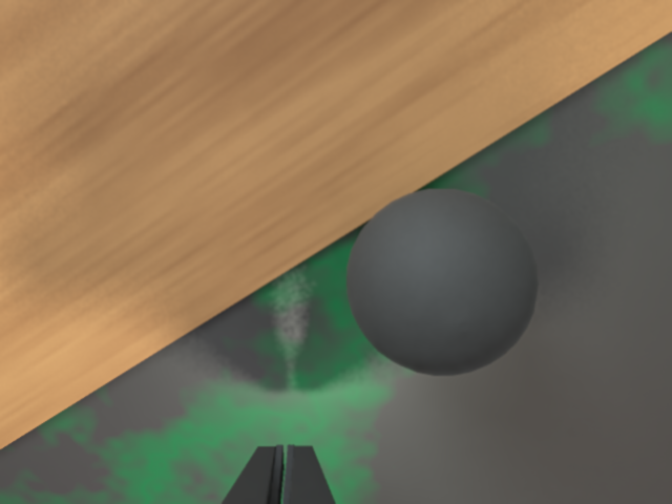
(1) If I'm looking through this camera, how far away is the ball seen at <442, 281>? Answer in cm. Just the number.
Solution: 8.6
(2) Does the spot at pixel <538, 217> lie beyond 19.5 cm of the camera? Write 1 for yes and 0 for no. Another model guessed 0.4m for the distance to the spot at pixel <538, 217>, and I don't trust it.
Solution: 0.
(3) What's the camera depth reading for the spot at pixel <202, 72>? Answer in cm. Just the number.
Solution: 11.1
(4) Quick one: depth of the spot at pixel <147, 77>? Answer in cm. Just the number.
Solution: 11.1
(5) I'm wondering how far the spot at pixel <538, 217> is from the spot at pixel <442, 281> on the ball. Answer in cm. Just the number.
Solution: 5.5
